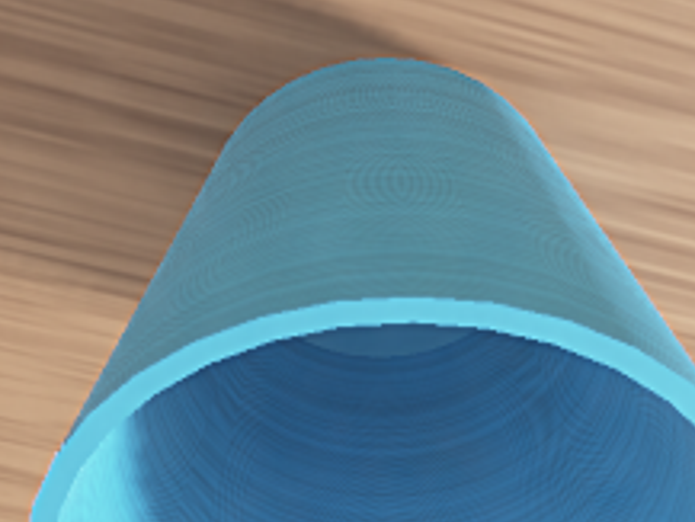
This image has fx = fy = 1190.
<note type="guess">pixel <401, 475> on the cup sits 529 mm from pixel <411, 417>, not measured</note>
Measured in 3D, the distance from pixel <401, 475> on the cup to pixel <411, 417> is 13 mm.
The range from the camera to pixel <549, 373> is 197 mm.
